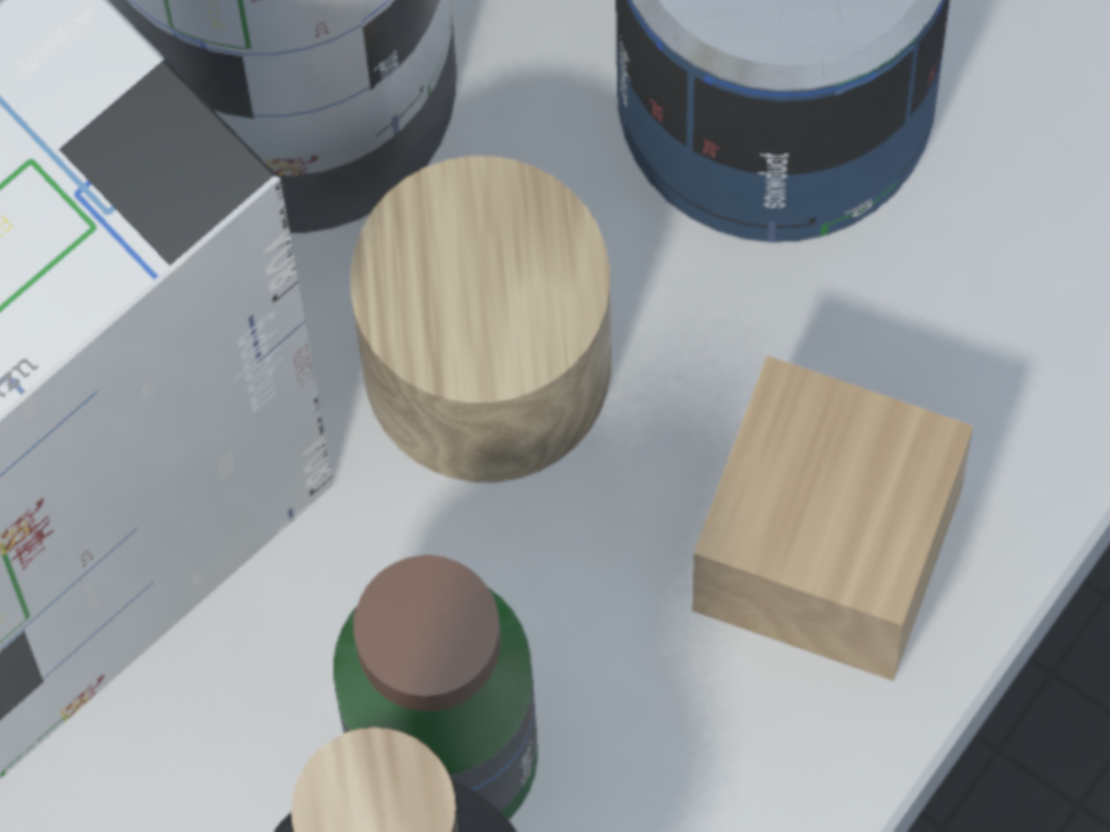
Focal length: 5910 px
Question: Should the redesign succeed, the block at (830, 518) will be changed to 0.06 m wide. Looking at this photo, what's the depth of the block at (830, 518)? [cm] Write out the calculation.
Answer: Physical size ≈ 5.0 cm
Opposite edges: (722, 480), (938, 555)
Size in pixels = √((938 − 722)² + (555 − 480)²) = 229 px
Distance = focal length × physical size / size in pixels = 5910 × 5.0 / 229 = 129.0 cm
